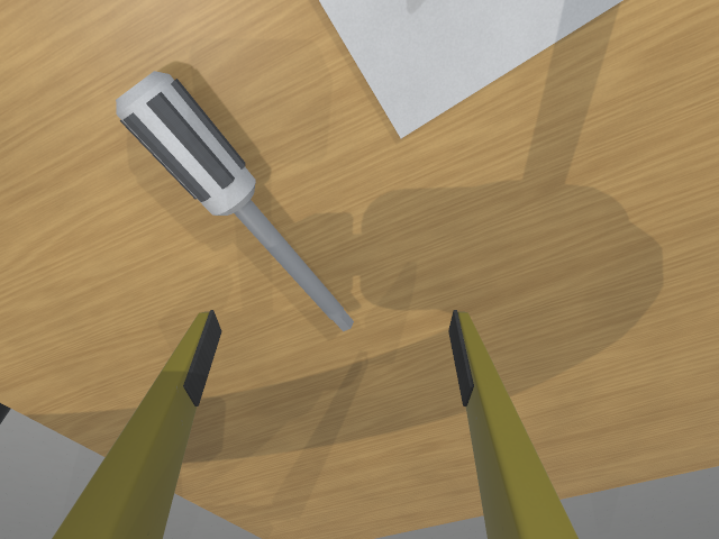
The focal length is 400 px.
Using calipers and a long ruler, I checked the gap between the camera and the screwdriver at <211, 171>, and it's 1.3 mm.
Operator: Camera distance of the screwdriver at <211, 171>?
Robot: About 132 mm, going by the photo. Is 1.3 mm a typo?
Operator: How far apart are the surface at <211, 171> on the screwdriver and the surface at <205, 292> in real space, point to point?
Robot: about 79 mm
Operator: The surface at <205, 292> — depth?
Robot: about 193 mm
